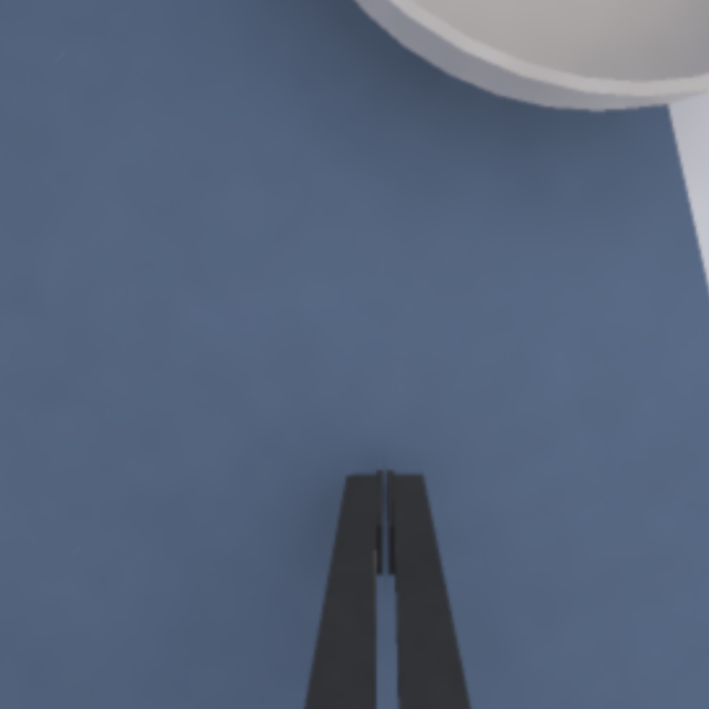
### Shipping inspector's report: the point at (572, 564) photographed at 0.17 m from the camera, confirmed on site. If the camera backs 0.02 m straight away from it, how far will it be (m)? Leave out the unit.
0.19

